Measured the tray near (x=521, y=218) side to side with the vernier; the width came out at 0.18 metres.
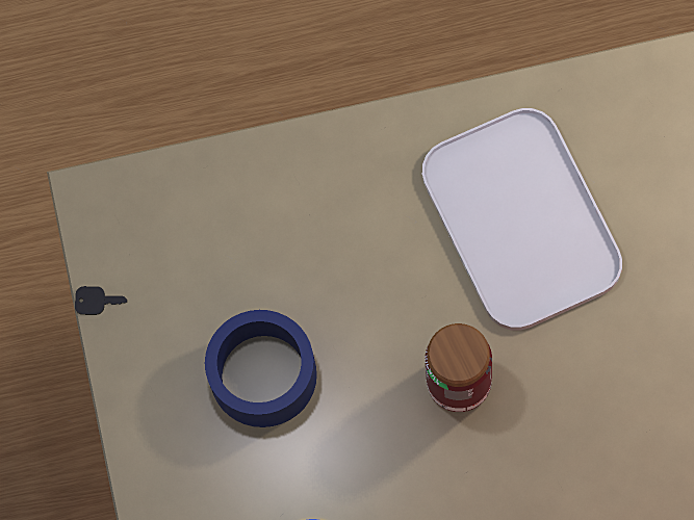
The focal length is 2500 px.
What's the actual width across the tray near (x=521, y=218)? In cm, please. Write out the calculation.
Real size ≈ 18.0 cm (given)
No estimate is needed, so the answer is 18.0 cm.
